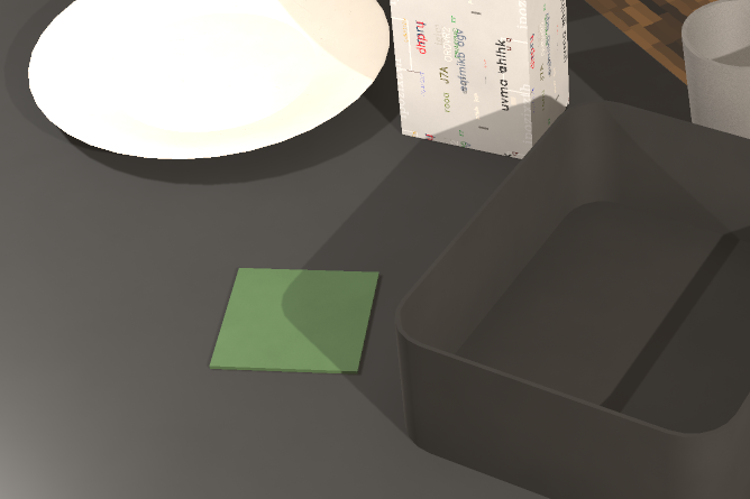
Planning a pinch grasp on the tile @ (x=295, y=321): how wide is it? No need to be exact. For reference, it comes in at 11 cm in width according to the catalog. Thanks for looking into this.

11 cm

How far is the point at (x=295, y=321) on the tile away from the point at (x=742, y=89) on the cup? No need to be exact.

38 cm

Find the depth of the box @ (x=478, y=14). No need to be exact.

164 cm

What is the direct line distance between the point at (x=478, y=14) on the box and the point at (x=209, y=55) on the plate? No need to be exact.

32 cm

